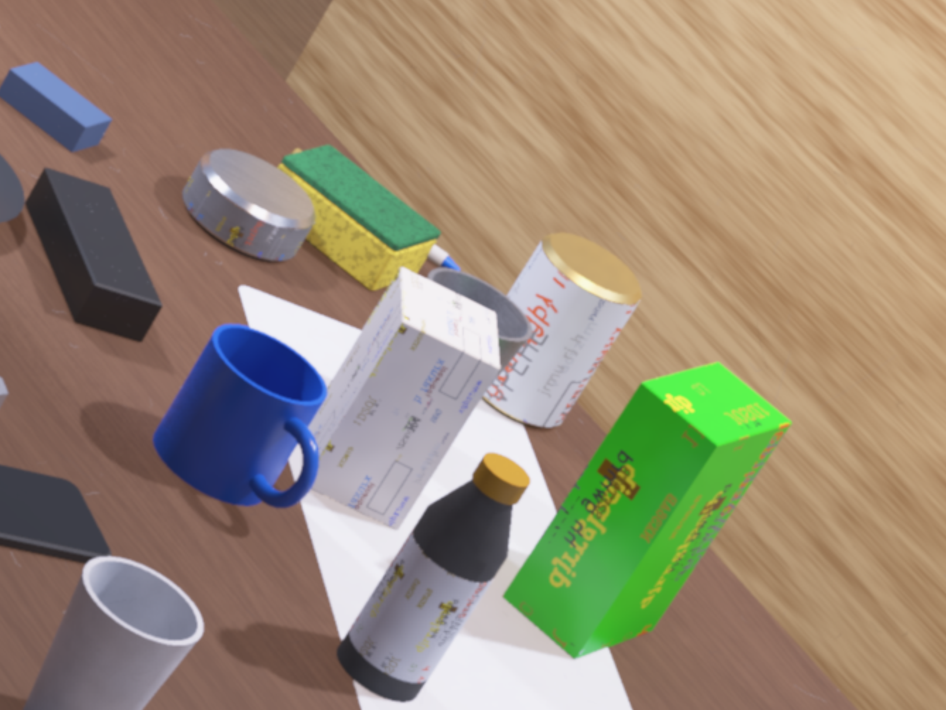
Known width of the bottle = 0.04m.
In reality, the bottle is 0.04m wide.
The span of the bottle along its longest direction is 0.12m.
